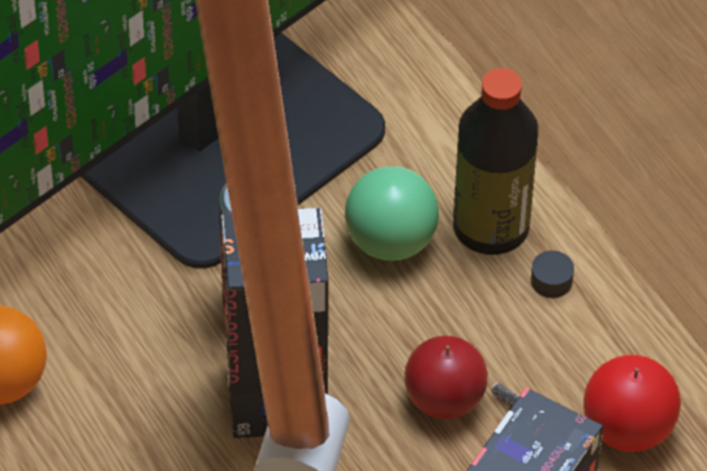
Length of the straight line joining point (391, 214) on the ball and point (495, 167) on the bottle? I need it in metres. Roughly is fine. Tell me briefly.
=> approx 0.1 m
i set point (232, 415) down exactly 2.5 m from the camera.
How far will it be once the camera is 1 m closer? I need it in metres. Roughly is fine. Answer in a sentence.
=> That comes to 1.5 m.
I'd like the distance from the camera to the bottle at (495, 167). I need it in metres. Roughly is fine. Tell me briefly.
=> Depth: 2.5 m.
